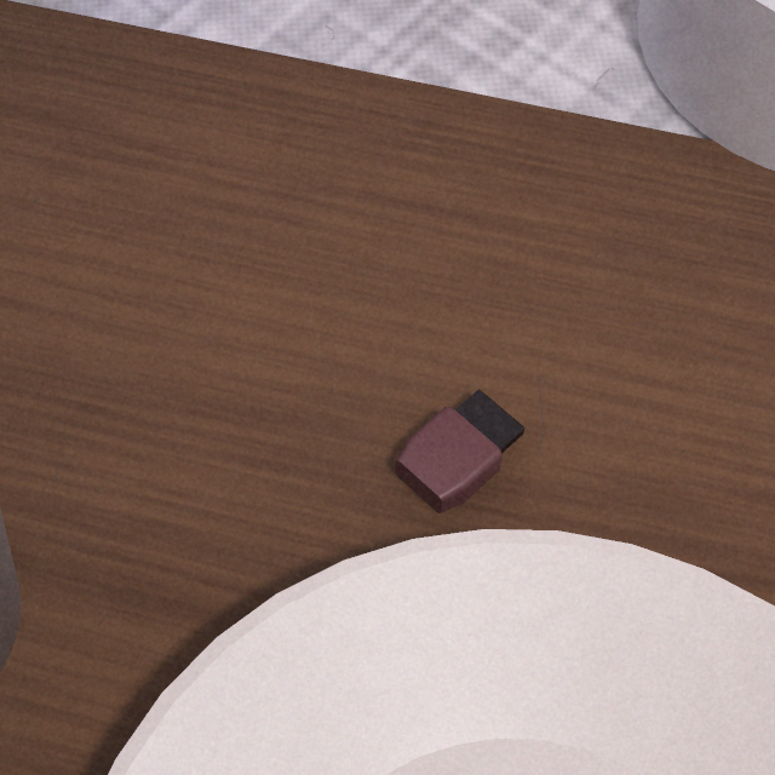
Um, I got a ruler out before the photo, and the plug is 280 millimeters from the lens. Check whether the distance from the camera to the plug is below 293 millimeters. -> yes
